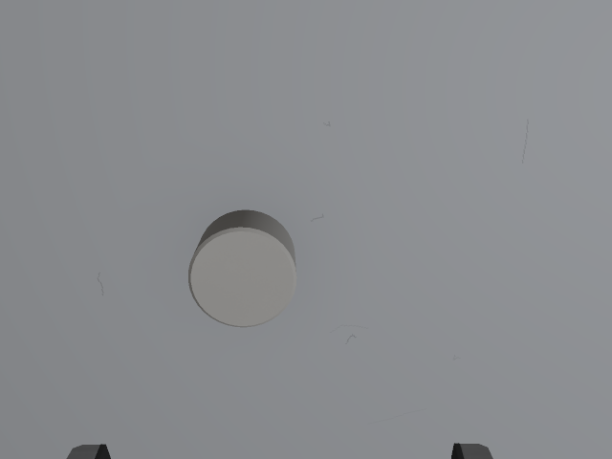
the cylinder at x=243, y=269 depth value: 0.22m
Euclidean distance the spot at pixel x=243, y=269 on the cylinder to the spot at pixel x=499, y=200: 0.127m
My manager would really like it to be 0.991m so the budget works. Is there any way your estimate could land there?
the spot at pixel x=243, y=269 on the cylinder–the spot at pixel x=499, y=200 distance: 0.127m
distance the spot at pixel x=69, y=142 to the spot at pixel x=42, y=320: 0.091m
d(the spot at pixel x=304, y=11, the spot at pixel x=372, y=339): 0.161m
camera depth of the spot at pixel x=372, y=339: 0.268m
